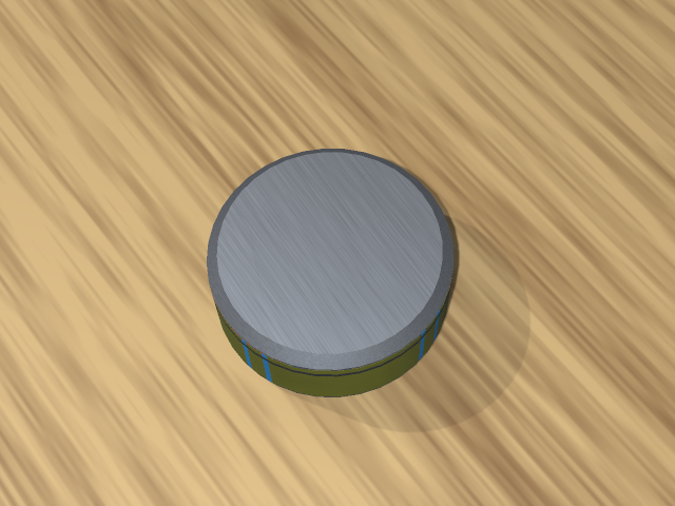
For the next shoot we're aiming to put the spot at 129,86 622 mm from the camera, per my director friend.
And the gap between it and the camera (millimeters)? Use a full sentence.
The distance from the camera to the spot at 129,86 is 468 mm.
